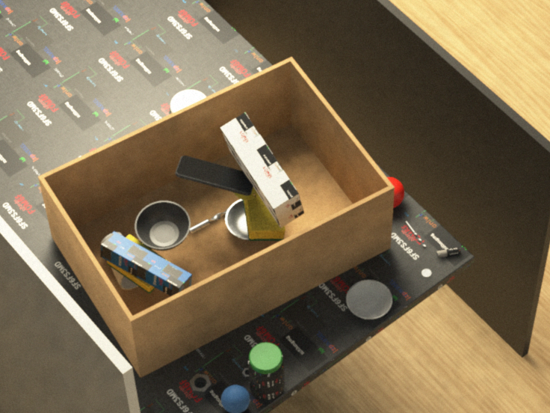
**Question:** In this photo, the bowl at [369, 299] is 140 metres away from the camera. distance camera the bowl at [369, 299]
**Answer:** Roughly 3.54 metres. The 140 metres figure must have the wrong number or unit.

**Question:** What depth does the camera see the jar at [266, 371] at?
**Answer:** About 3.32 metres.

